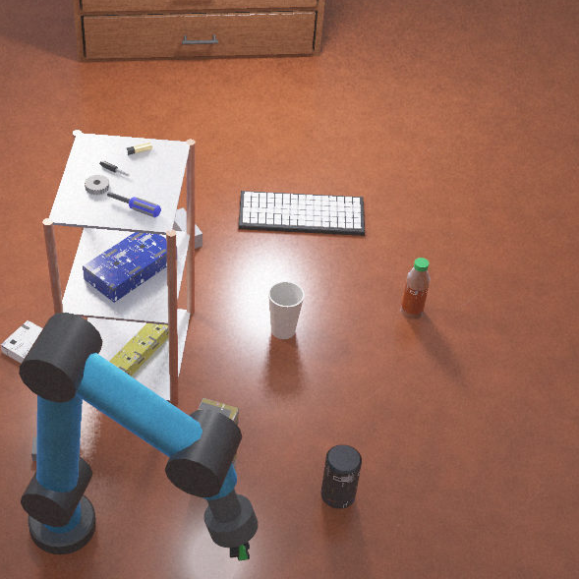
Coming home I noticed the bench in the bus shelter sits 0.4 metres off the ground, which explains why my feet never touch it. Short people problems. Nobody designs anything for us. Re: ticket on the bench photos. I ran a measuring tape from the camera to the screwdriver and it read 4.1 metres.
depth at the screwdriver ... 4.1 metres
